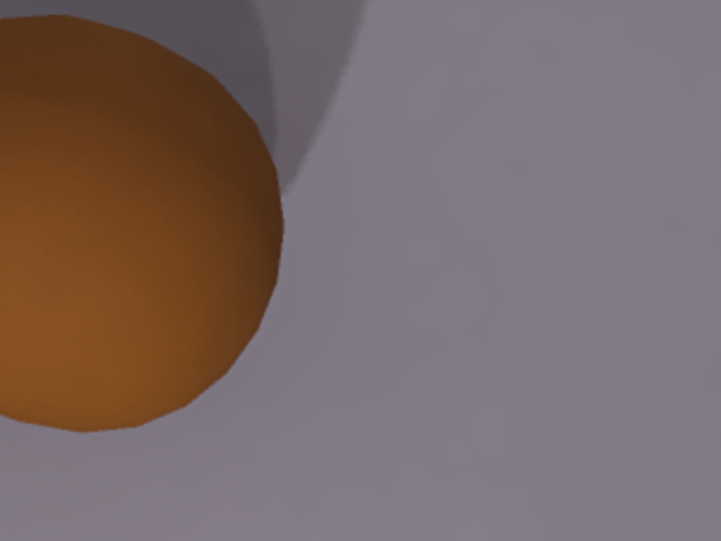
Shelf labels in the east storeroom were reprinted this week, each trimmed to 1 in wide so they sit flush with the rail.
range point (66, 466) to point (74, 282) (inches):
3.2
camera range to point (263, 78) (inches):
24.7
